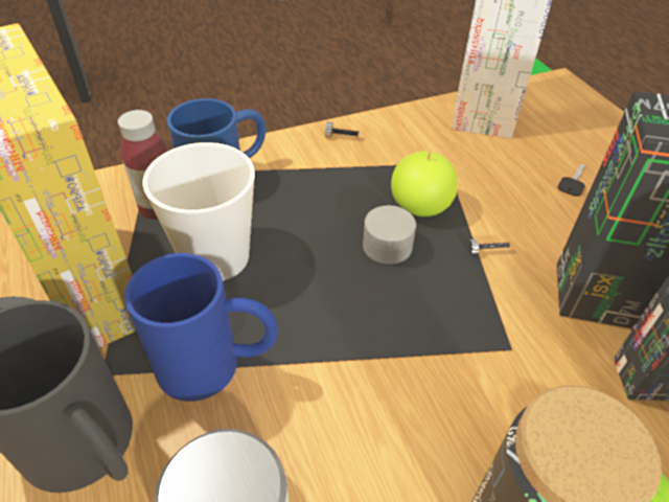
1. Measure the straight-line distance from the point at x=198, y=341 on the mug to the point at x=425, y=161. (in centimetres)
28.9
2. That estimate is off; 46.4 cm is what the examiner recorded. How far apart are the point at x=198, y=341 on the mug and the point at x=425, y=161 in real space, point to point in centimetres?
46.4
